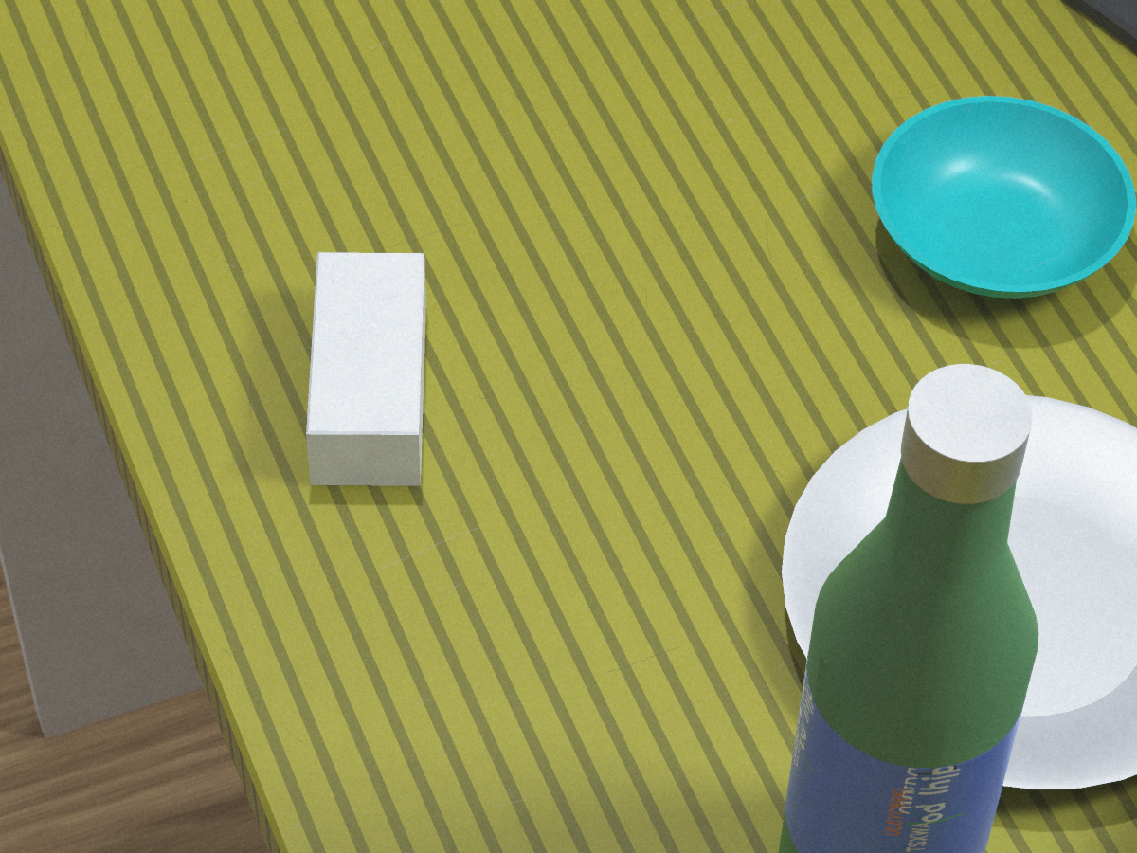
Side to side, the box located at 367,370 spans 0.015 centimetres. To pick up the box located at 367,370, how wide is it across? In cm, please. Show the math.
0.015 centimetres can't be right, so I'll go by the picture.
Depth ≈ 97.5 cm
Endpoints: (310, 367), (423, 370)
Apparent size = √((423 - 310)² + (370 - 367)²) = 113 px
Focal length ≈ 2940 px
Real size = depth · apparent size / focal length = 97.5 · 113 / 2940 = 3.7 cm
